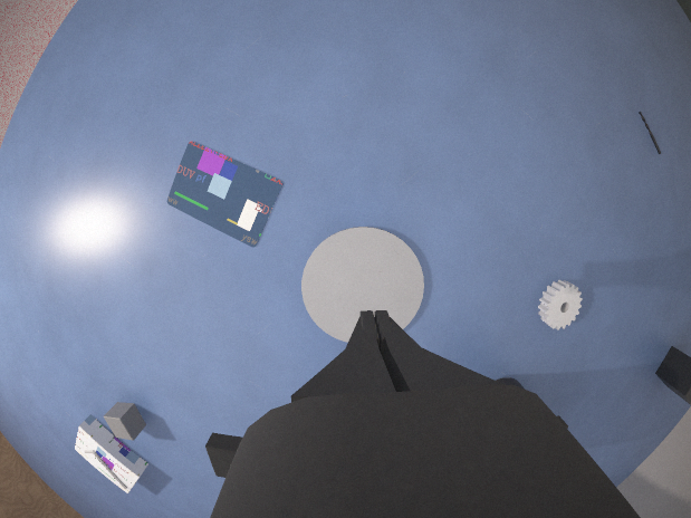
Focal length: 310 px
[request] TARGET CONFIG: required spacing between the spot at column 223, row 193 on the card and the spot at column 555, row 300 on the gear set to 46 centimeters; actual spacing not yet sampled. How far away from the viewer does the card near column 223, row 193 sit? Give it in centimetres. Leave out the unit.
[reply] 22
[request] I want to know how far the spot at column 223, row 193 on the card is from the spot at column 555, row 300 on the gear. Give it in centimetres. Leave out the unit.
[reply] 28
